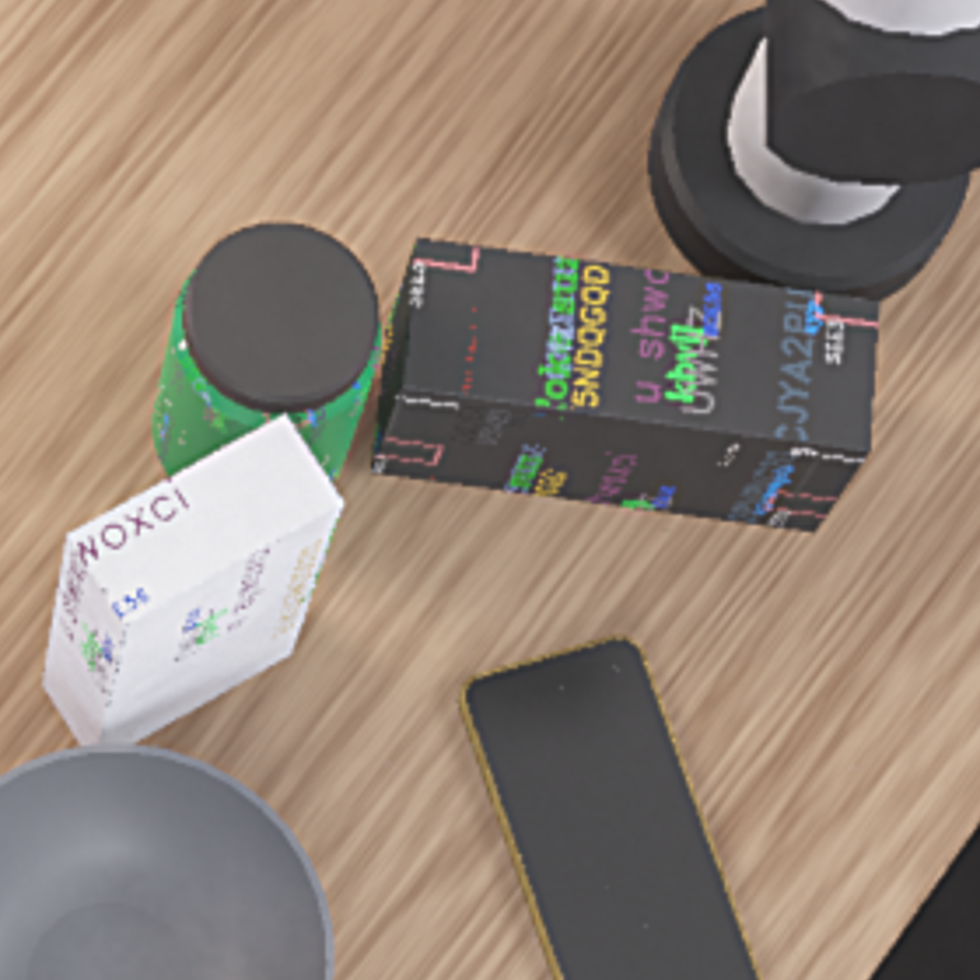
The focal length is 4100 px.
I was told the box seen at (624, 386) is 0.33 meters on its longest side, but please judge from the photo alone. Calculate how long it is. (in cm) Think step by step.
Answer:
Distance ≈ 150.6 cm
Edges: (383, 353), (868, 419)
Apparent size = √((868 − 383)² + (419 − 353)²) = 489 px
Physical size = distance × apparent size ÷ focal length = 150.6 × 489 ÷ 4100 = 18.0 cm
